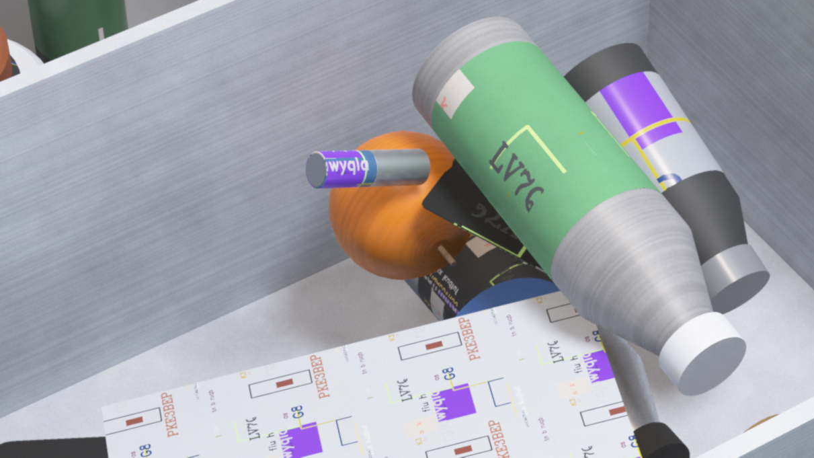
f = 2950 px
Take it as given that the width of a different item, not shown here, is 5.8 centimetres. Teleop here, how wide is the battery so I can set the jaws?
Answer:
1.4 centimetres
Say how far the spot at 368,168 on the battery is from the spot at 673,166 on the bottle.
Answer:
12 centimetres
